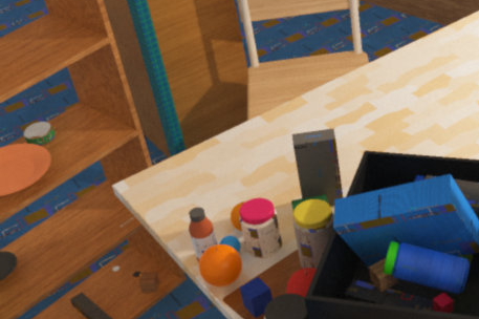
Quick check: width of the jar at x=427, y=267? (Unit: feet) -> It measures about 0.2 feet.
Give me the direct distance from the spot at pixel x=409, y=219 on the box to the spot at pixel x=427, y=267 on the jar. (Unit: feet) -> That's roughly 0.3 feet.
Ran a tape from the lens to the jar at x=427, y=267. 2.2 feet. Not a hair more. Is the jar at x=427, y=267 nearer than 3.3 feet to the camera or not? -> Yep.
